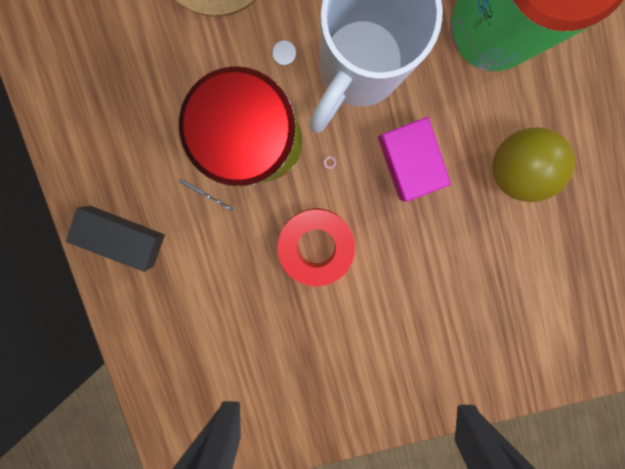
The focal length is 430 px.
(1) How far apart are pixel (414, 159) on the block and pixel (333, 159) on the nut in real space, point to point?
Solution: ~2.6 inches
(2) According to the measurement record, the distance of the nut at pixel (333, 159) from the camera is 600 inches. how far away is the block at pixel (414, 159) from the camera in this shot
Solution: The depth is 13.2 inches.
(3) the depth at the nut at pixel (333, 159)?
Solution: 600 inches can't be right. It looks like about 14.1 inches.
